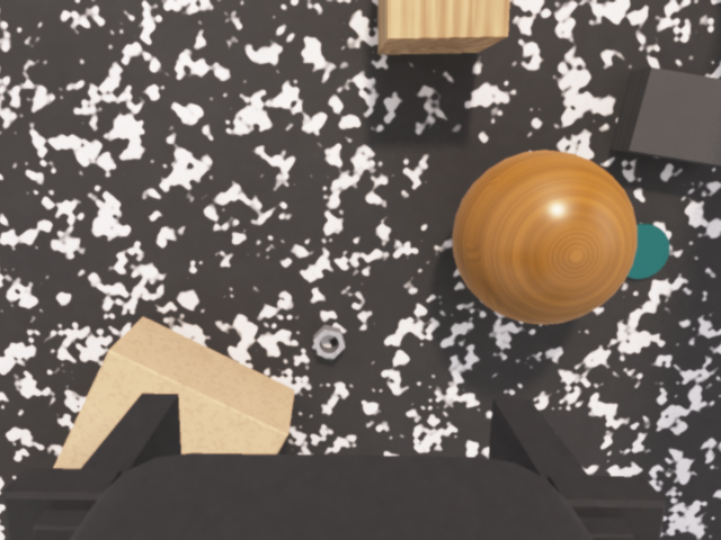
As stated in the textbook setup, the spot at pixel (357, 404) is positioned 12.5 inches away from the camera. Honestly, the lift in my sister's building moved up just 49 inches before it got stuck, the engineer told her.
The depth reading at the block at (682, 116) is 10.6 inches.
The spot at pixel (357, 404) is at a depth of 12.5 inches.
